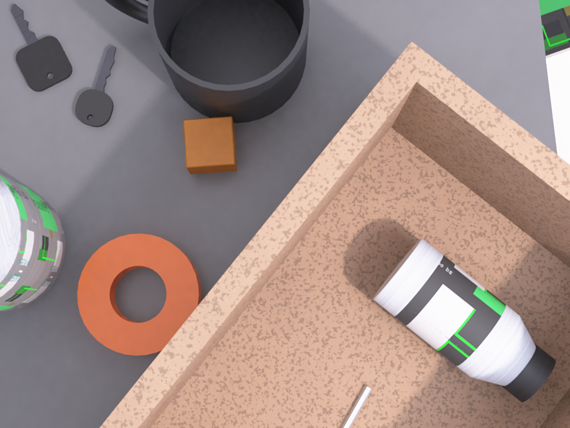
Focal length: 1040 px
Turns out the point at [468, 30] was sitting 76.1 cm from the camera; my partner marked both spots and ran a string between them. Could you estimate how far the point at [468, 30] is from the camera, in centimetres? 76.1 cm
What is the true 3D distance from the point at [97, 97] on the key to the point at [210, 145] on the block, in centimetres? 9.7 cm
